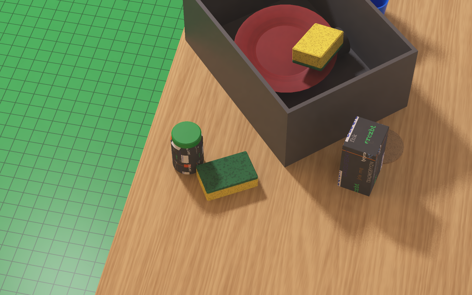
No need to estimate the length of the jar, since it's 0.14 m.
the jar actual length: 0.14 m
